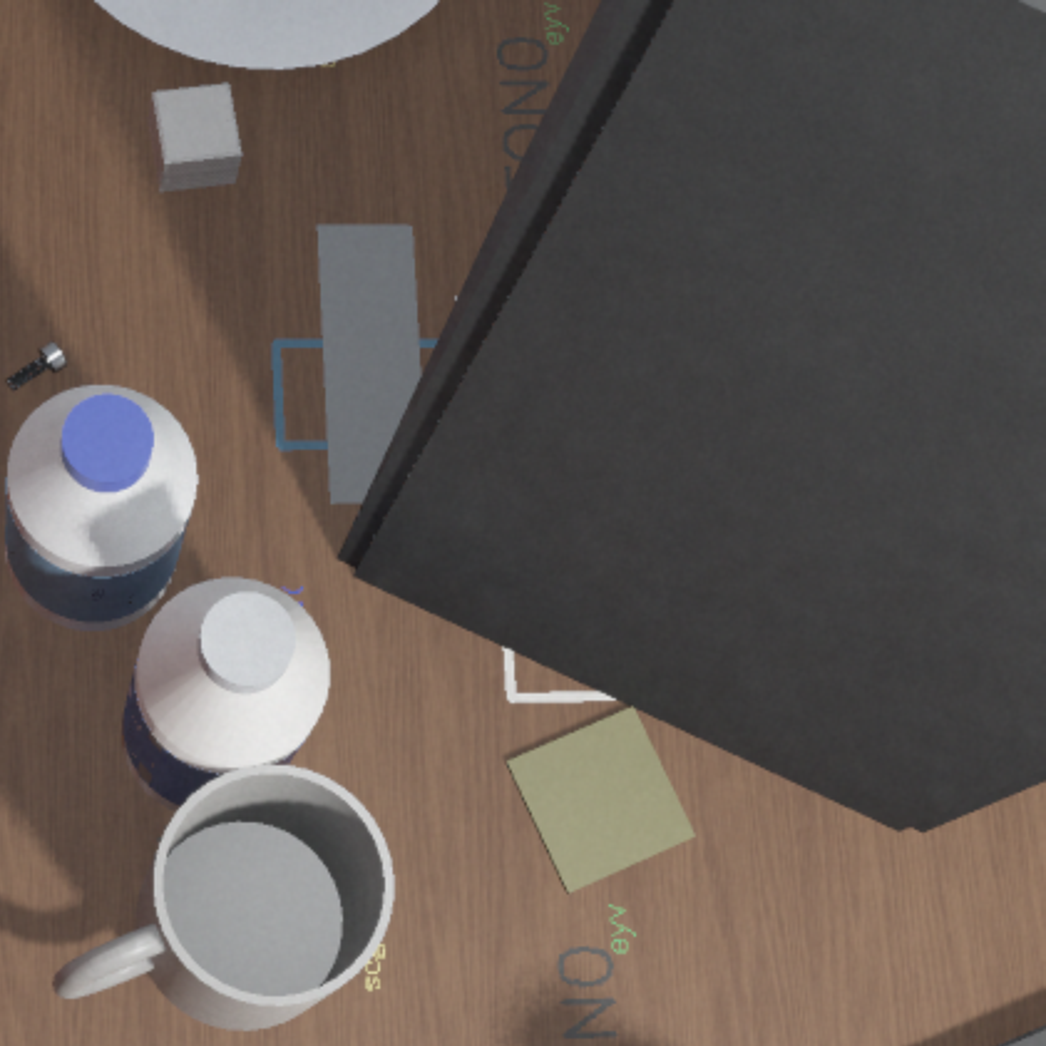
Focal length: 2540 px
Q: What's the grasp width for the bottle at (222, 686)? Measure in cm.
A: 6 cm
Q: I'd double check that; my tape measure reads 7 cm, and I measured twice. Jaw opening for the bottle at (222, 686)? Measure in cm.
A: 7 cm
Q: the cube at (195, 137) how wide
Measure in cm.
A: 4 cm
